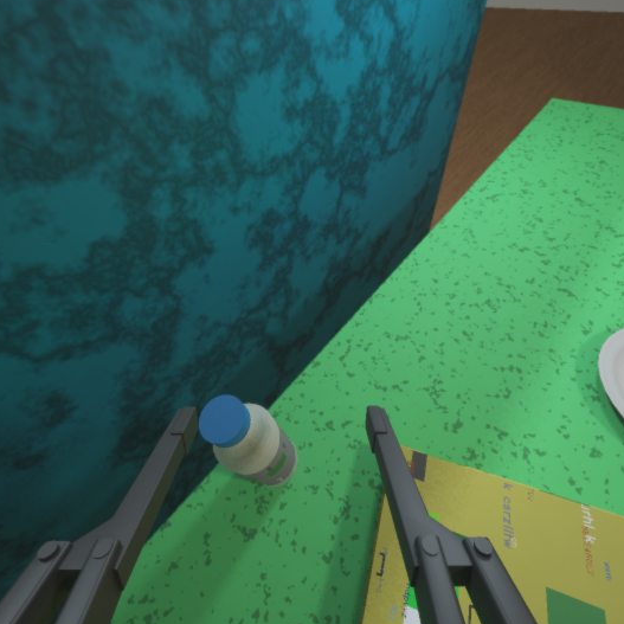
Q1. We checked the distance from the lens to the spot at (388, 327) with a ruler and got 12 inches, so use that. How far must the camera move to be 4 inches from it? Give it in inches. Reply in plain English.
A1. Going by the figure you gave, it's 8 inches.

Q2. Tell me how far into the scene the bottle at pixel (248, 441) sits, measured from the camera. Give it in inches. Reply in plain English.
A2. That's 6.3 inches.

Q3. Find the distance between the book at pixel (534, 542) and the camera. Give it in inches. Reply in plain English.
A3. It's 7.2 inches away.

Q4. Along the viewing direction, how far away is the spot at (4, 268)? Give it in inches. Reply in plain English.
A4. It's 7.9 inches away.

